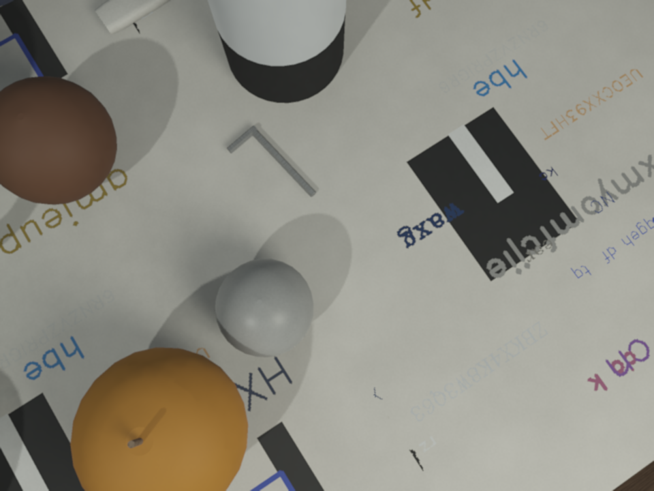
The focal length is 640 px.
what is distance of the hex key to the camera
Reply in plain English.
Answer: The camera sees the hex key at a depth of 12.3 inches.
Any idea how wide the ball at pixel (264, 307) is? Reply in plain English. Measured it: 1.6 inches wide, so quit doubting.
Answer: Edge to edge, the ball at pixel (264, 307) spans 1.6 inches.
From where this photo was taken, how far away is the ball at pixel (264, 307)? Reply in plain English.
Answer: Seen from the camera, the ball at pixel (264, 307) lies at a depth of 10.2 inches.
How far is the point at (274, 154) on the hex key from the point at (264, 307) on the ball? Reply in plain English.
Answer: The 3D distance between the point at (274, 154) on the hex key and the point at (264, 307) on the ball comes to 3.5 inches.
